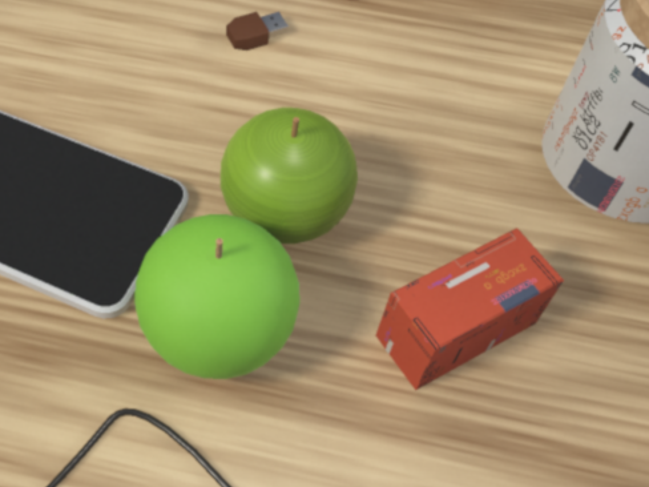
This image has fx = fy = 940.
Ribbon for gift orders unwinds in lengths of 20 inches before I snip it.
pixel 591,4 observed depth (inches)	20.8
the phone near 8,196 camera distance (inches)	16.1
